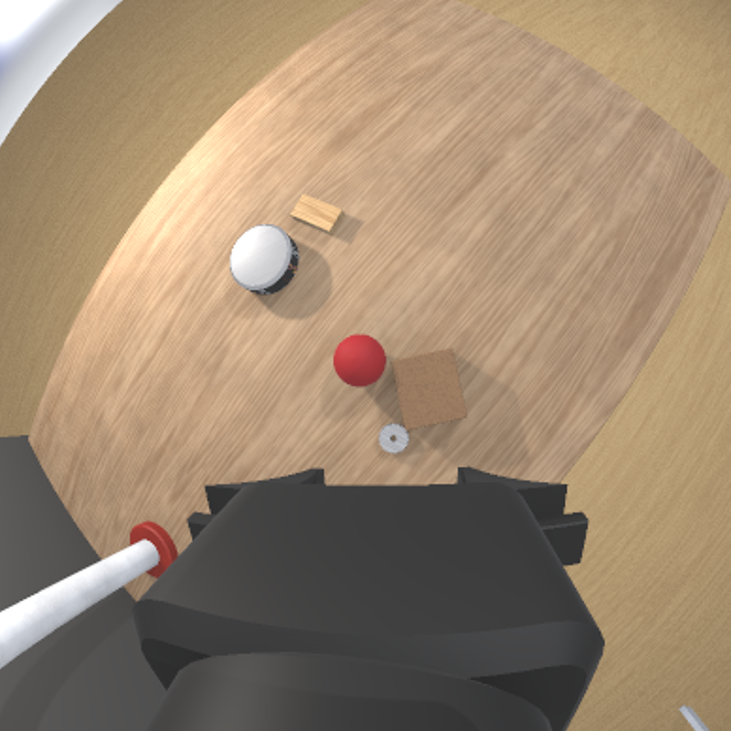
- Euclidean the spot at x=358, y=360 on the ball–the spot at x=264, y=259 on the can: 17.4 centimetres
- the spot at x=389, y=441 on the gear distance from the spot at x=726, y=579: 176.1 centimetres
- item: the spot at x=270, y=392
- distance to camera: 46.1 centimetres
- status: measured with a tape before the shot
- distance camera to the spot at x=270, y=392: 46.1 centimetres
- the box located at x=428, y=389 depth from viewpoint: 38.8 centimetres
